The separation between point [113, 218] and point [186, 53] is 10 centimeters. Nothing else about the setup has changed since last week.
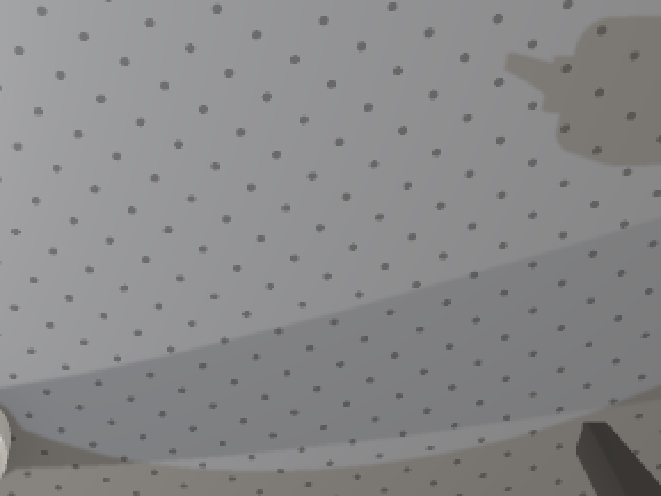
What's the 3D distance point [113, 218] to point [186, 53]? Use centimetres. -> 10 centimeters
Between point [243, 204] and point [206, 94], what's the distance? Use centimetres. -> around 6.6 centimeters
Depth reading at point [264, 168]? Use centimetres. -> around 45.9 centimeters
